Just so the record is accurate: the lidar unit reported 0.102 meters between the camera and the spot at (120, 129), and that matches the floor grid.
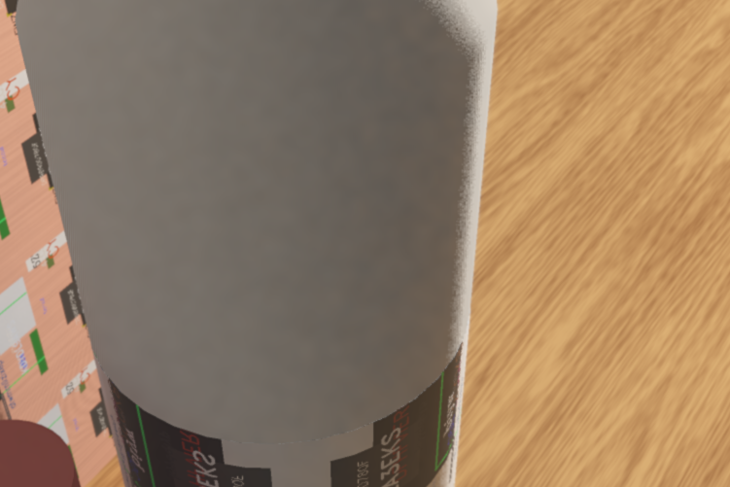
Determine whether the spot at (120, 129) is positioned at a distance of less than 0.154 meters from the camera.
yes

